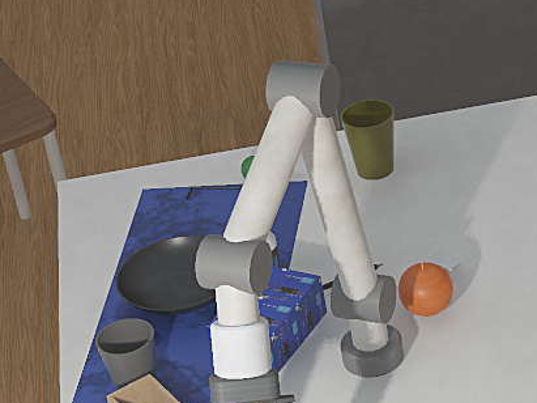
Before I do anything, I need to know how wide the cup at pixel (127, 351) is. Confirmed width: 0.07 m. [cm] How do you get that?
Physical size: about 7.0 cm (given)
Answer: 7.0 cm
